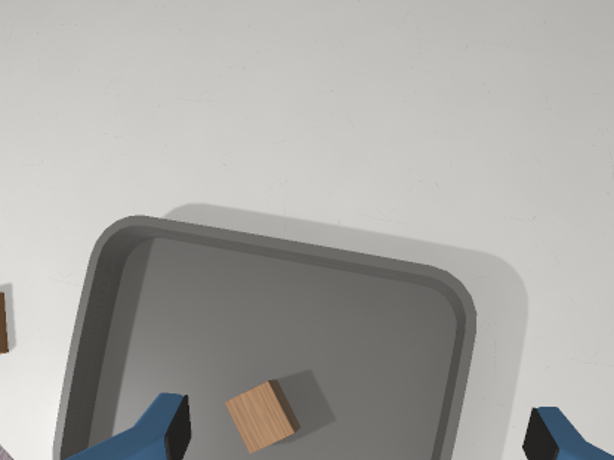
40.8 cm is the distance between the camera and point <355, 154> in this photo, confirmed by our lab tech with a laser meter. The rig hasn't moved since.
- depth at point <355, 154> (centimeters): 40.8
